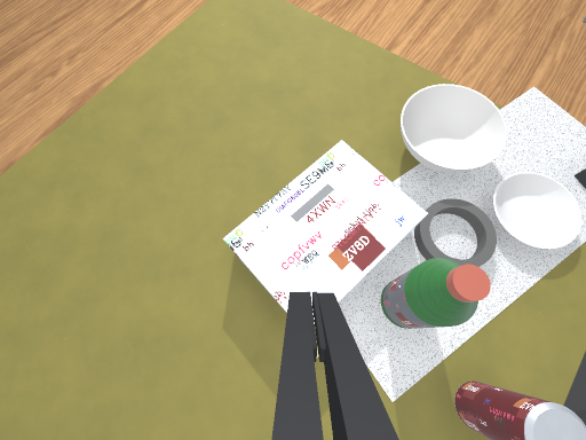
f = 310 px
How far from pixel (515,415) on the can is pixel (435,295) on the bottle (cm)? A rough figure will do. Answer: 12
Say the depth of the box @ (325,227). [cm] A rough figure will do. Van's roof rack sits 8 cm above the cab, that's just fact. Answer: 38
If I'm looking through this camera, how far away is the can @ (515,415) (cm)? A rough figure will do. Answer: 27
